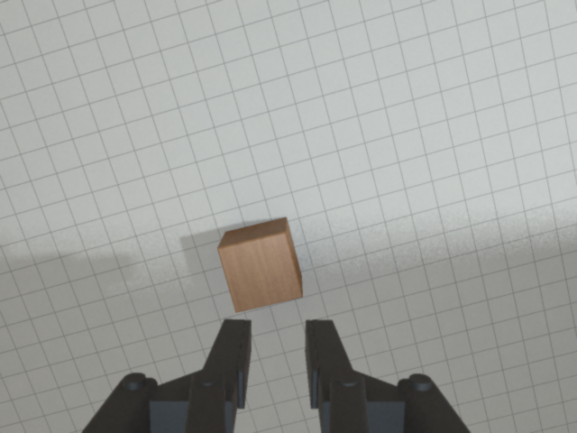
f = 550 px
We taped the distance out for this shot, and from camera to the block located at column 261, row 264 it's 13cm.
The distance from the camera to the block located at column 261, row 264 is 13cm.
